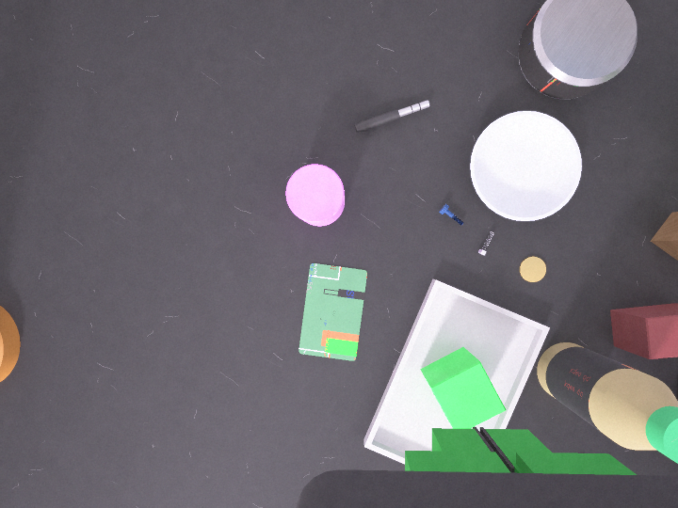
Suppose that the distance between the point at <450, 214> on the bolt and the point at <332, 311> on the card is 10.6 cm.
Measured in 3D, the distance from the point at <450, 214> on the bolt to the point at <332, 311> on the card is 10.6 cm.
